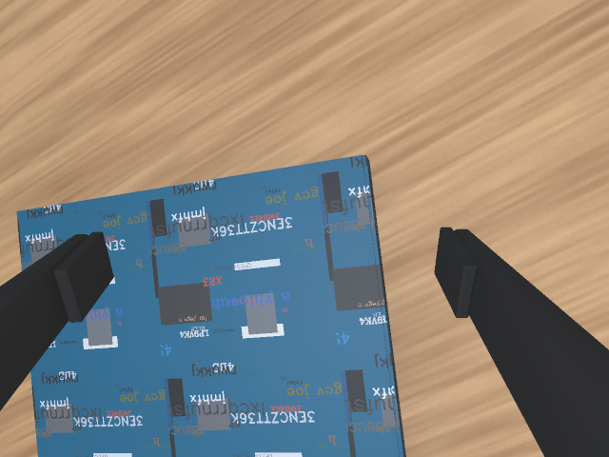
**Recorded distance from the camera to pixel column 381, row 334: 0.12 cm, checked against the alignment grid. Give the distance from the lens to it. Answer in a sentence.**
It looks closer to 0.117 m, so I'd double-check that 0.12 cm.

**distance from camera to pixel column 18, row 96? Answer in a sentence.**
It's 0.16 m away.

